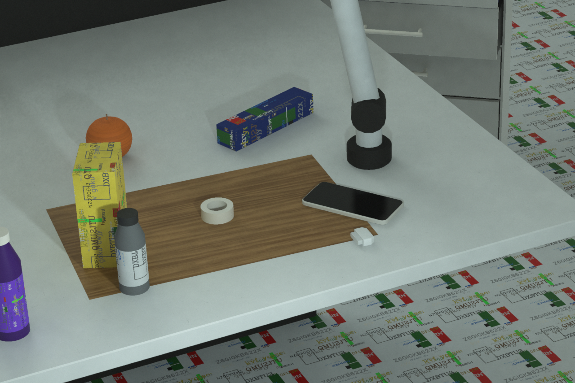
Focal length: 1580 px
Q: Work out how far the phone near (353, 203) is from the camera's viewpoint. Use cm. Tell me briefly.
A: About 248 cm.
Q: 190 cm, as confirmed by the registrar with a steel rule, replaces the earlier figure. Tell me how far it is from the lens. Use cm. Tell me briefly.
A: The answer is 190 cm.
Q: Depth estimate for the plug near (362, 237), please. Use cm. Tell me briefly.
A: 182 cm.
